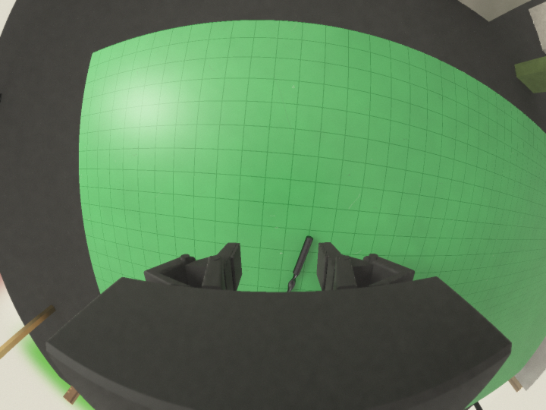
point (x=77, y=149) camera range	0.82m.
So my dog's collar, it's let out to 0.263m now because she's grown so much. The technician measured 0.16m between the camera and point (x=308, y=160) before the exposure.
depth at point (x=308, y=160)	0.16m.
